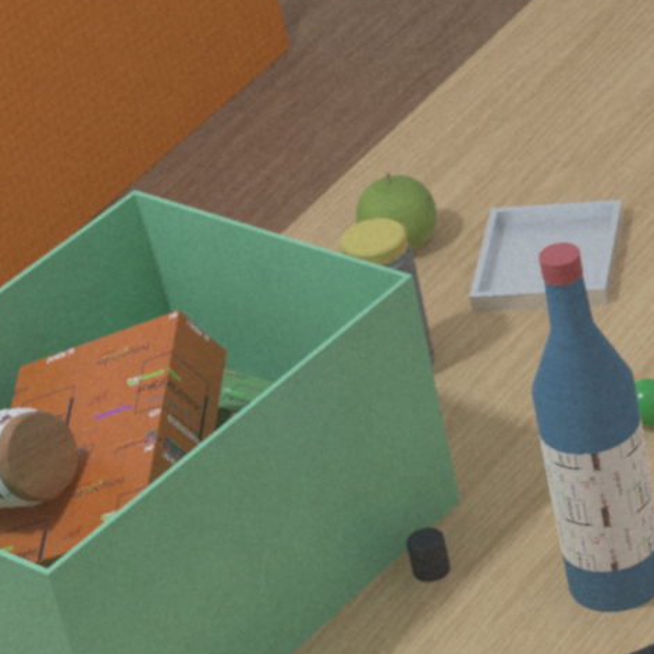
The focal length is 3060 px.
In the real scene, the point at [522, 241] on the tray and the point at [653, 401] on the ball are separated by 0.3 metres, point to point.
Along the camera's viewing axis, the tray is 2.8 metres out.
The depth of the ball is 2.5 metres.
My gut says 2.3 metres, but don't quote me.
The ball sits 2.5 metres from the camera.
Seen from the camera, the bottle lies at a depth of 2.2 metres.
